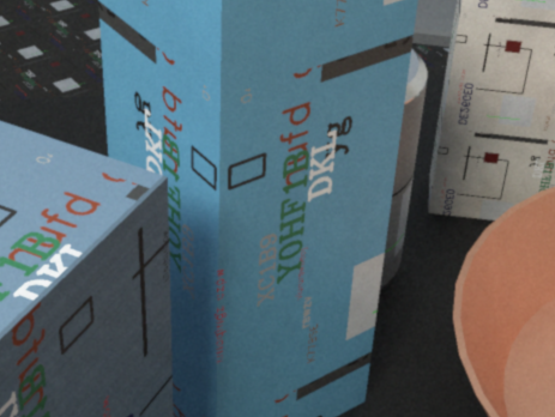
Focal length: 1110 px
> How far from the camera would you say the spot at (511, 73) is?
The camera is 50.8 cm from the spot at (511, 73).
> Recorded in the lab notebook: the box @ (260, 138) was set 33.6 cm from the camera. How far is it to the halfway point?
That would be 16.8 cm.
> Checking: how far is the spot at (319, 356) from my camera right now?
It's 41.7 cm away.
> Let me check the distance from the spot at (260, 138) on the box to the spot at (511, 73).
I get 21 cm.
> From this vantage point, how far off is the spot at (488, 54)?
50.5 cm from the camera.
